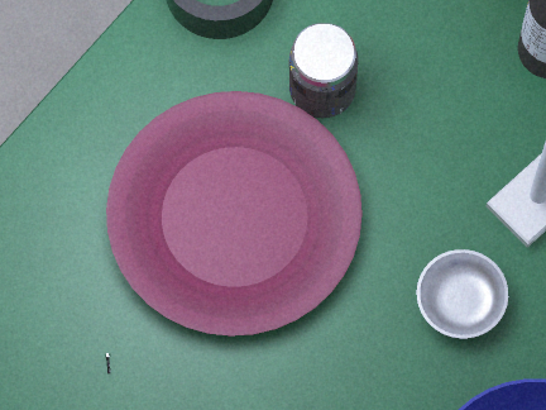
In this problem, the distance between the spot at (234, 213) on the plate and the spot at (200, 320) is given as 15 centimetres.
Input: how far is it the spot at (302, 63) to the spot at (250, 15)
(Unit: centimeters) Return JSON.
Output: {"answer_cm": 14}
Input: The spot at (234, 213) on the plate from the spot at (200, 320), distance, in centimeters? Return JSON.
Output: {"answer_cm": 15}
